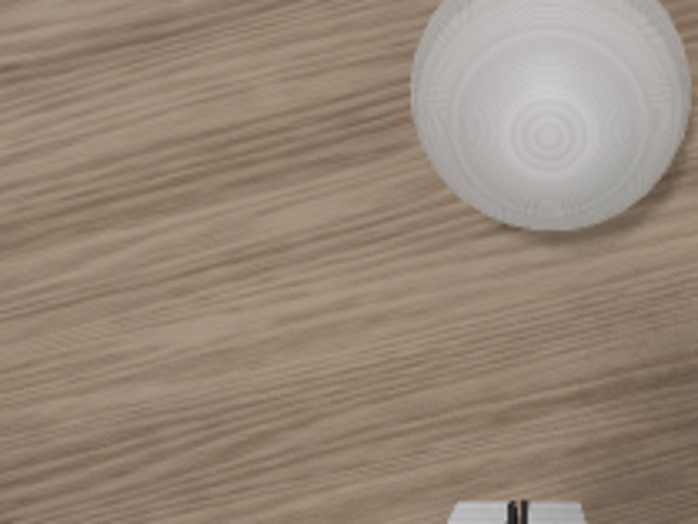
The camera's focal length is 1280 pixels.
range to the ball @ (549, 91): 10.6 inches
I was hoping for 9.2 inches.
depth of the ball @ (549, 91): 10.6 inches
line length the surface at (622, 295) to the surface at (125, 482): 6.2 inches
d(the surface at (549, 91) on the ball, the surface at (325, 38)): 3.5 inches
